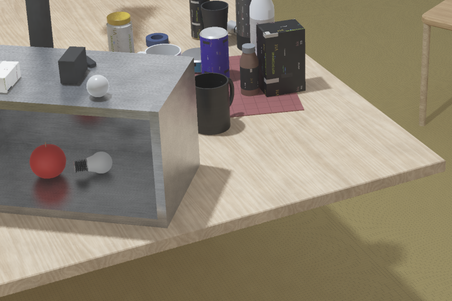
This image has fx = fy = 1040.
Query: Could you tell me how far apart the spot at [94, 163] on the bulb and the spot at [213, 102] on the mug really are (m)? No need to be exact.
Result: About 0.3 m.
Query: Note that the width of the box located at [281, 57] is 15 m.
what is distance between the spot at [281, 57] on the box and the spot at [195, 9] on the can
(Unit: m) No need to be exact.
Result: About 0.4 m.
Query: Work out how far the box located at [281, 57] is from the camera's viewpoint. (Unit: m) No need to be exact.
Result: About 2.3 m.
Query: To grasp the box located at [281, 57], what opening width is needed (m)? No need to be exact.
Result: About 0.1 m, going by the photo. Is 15 m a typo?
